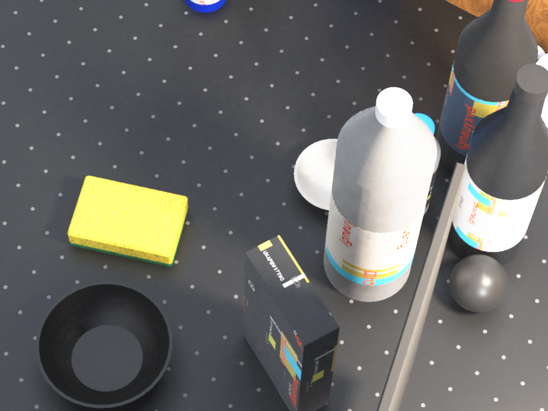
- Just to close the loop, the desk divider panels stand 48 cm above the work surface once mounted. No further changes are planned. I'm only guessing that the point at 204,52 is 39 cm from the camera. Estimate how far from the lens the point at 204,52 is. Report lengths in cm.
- about 168 cm
